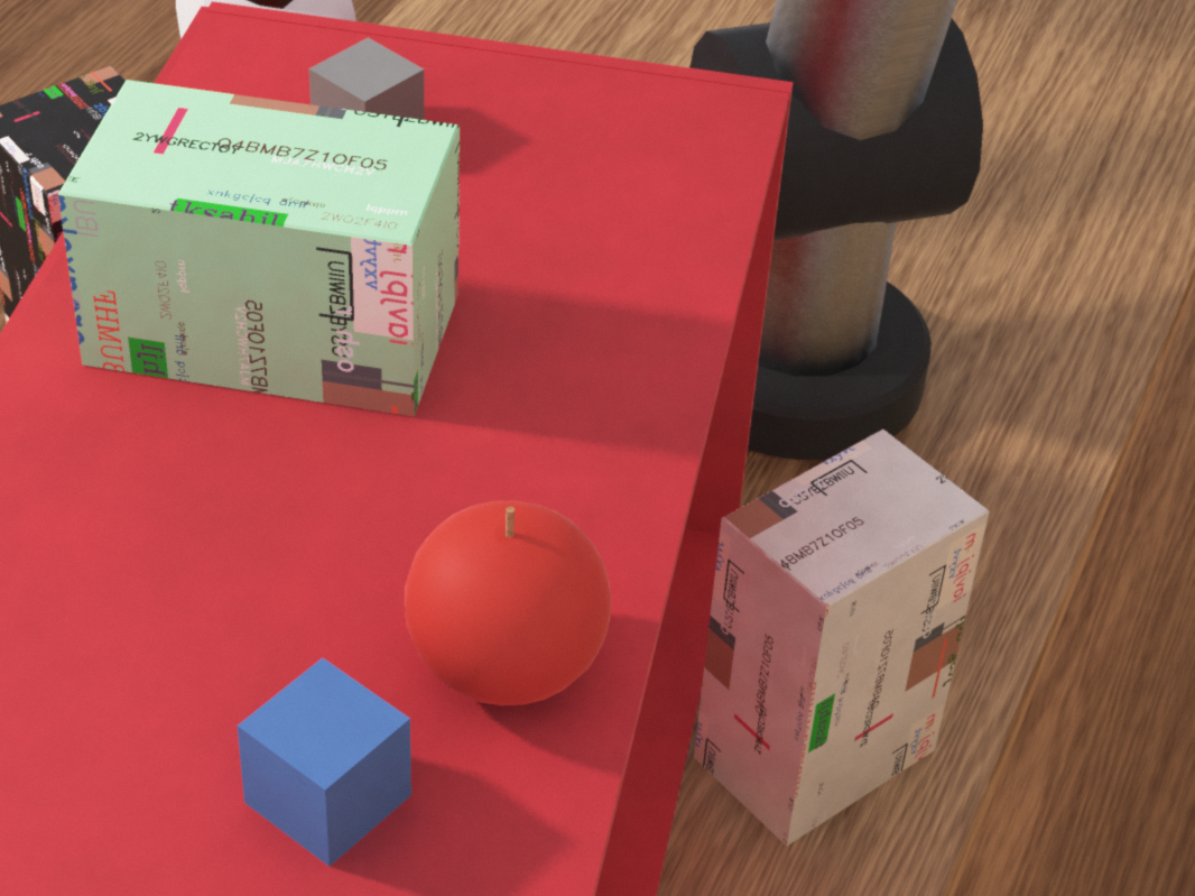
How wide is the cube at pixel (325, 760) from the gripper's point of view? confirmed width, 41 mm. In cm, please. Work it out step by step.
True span ≈ 4.1 cm (your figure)
No estimate is needed, so the answer is 4.1 cm.
